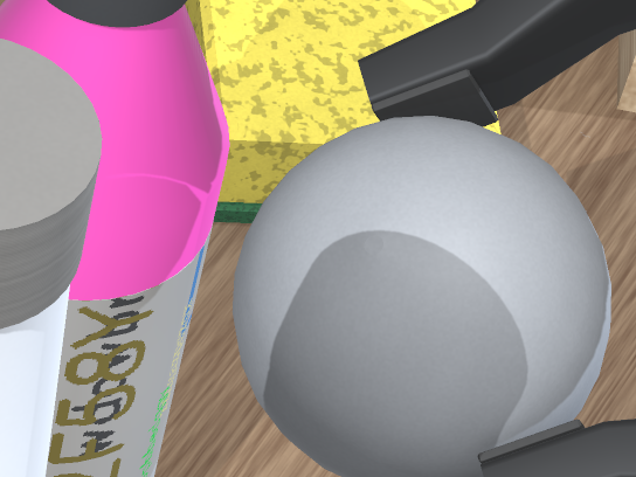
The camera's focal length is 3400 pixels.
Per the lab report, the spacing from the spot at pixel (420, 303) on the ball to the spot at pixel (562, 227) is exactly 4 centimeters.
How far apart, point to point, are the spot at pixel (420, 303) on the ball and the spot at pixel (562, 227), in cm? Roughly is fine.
4 centimeters
